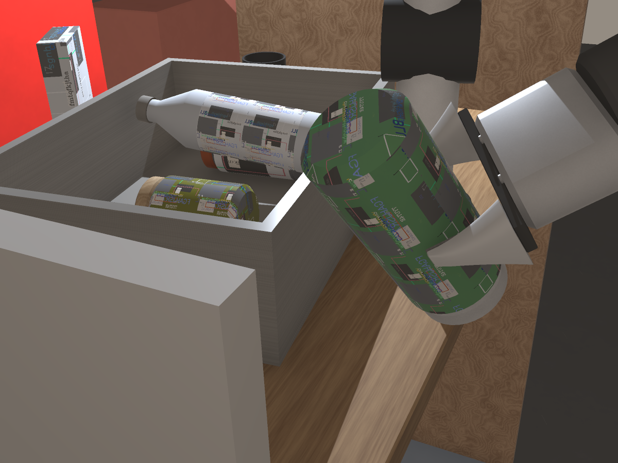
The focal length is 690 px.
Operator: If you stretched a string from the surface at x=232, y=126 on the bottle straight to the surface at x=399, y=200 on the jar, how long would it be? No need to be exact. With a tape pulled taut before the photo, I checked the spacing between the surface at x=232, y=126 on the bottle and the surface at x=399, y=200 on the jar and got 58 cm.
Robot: It comes to 58 cm.
